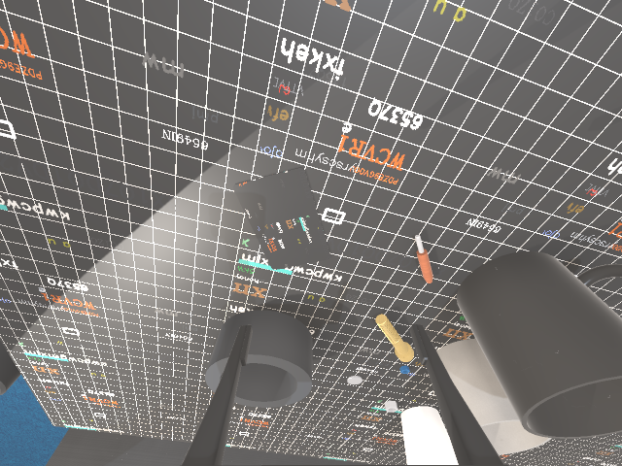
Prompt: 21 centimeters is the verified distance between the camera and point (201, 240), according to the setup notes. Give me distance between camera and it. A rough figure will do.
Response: 21 centimeters

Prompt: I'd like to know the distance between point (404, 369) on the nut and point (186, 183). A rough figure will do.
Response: 29 centimeters

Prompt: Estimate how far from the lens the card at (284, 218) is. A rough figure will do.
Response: 20 centimeters

